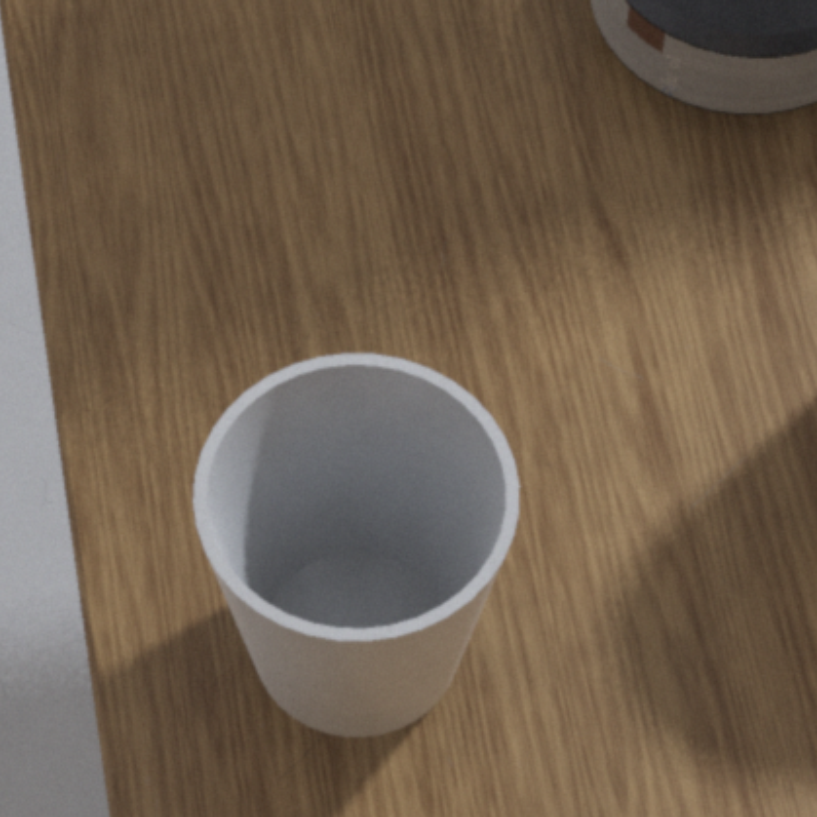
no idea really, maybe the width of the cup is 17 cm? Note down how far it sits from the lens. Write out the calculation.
True size ≈ 7.3 cm
Edge pixels: (195, 473), (485, 597)
Size in the image = √((485 − 195)² + (597 − 473)²) = 315 px
Focal length ≈ 3050 px
Distance from the camera = focal length × true size / size in the image = 3050 × 7.3 / 315 = 70.7 cm
